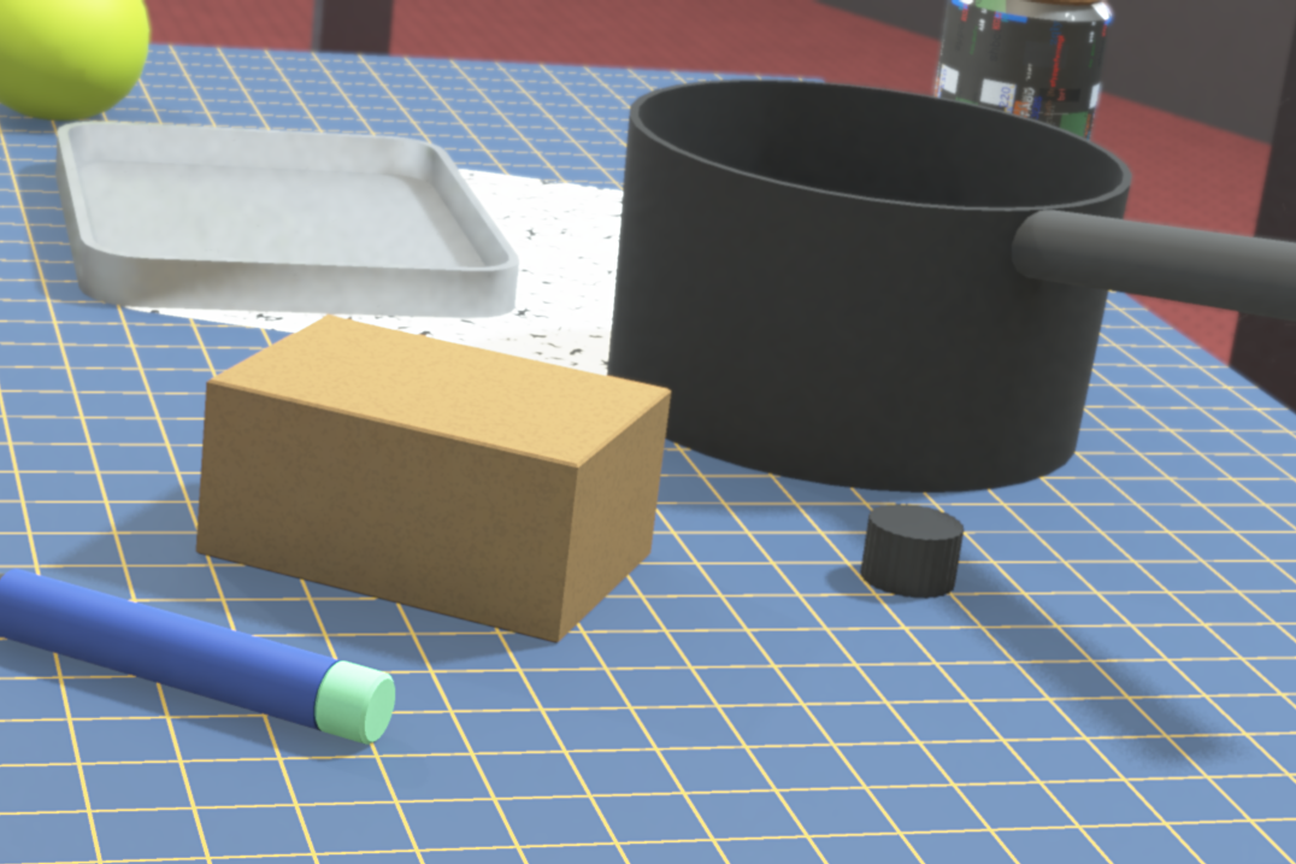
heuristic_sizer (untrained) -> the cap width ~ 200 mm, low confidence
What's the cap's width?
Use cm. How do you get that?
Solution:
Depth ≈ 81.3 cm
Edge pixels: (865, 544), (959, 558)
Apparent size = √((959 − 865)² + (558 − 544)²) = 95 px
Focal length ≈ 2790 px
Real size = depth × apparent size ÷ focal length = 81.3 × 95 ÷ 2790 = 2.8 cm
